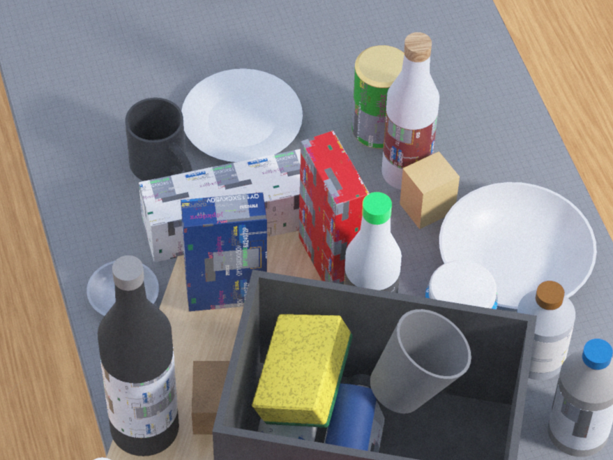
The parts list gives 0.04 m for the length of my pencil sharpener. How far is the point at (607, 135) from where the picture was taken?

3.22 m

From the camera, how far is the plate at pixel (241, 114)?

2.34 m

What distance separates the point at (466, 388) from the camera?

2.09 m

